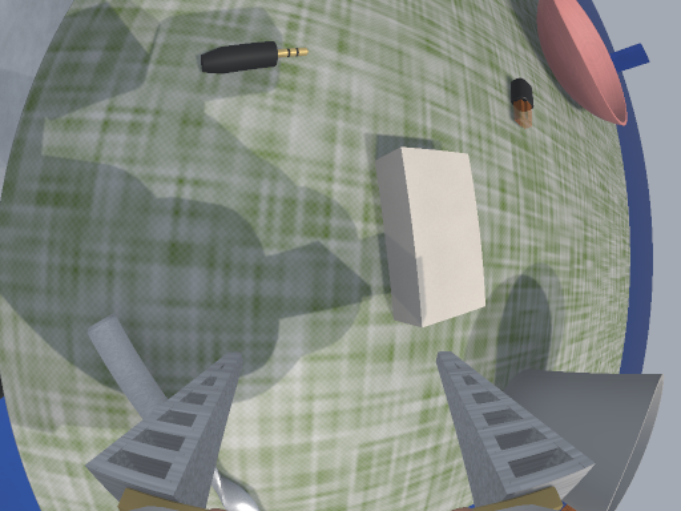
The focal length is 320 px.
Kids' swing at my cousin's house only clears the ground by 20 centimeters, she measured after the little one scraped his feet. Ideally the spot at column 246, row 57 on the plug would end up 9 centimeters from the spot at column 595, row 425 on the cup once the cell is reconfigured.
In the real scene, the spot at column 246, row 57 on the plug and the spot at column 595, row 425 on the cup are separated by 21 centimeters, point to point.
